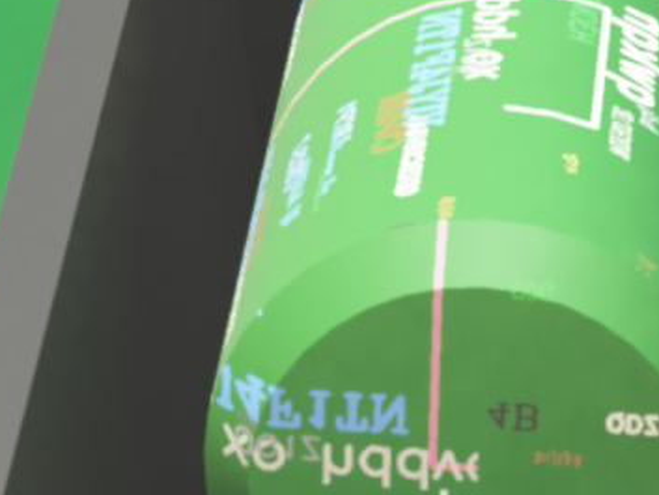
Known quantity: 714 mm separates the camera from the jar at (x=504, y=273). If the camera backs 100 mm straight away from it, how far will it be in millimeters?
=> That comes to 814 mm.
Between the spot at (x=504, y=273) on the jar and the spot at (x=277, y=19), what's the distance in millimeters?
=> 230 mm
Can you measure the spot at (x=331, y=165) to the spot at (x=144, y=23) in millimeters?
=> Straight line: 104 mm.
